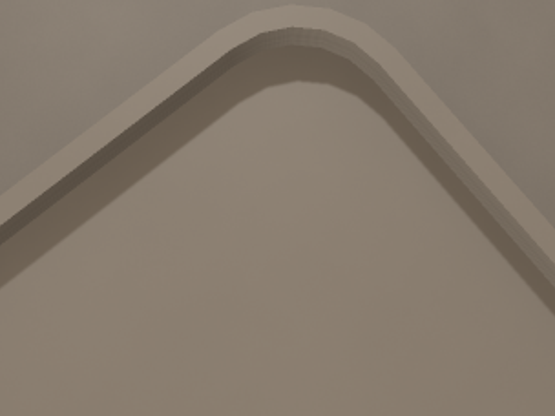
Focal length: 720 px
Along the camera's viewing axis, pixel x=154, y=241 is 193 mm out.
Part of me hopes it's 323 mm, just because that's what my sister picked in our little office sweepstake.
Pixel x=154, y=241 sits 193 mm from the camera.
